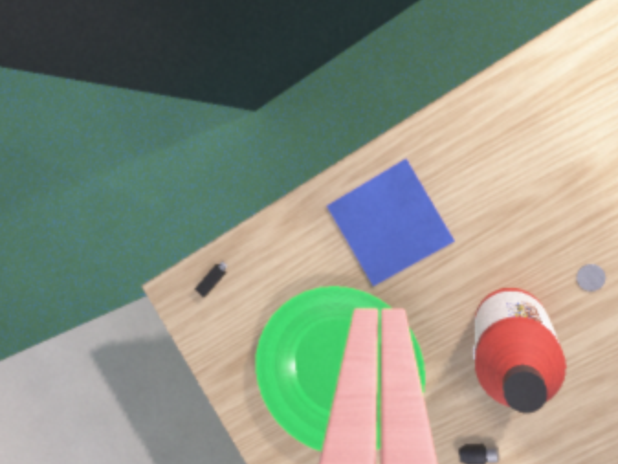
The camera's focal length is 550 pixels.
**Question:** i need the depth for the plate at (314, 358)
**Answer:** I'd say 0.58 m.

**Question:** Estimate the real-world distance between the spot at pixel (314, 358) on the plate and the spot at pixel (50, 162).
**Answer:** They're about 1.18 m apart.

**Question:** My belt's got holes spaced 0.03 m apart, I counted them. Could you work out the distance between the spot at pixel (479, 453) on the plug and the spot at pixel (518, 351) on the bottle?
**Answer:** My estimate is 0.19 m.

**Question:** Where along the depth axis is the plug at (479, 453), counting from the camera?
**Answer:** Its depth is about 0.53 m.

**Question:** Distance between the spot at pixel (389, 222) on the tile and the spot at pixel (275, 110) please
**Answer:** 0.83 m

